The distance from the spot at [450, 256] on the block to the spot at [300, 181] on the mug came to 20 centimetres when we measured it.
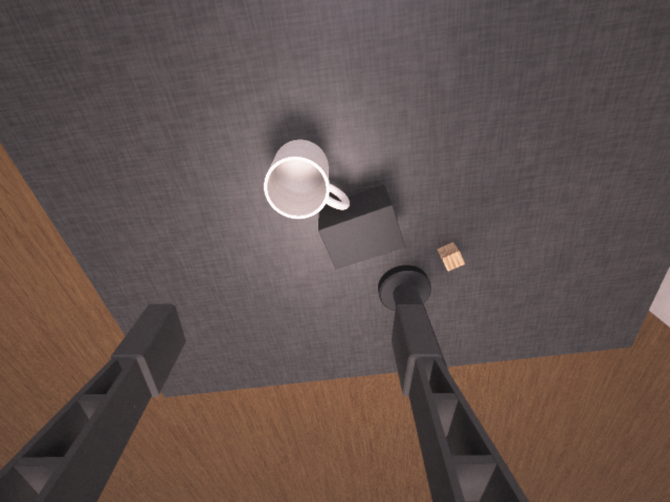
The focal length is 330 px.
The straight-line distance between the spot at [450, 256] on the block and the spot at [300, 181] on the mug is 20 centimetres.
